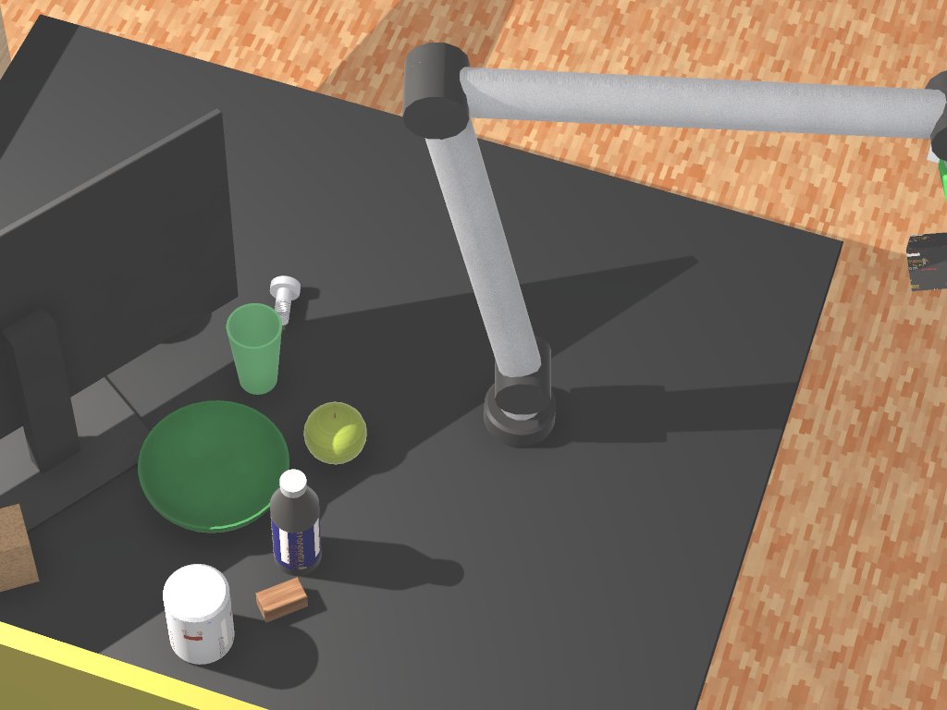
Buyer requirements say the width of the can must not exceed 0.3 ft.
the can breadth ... 0.2 ft
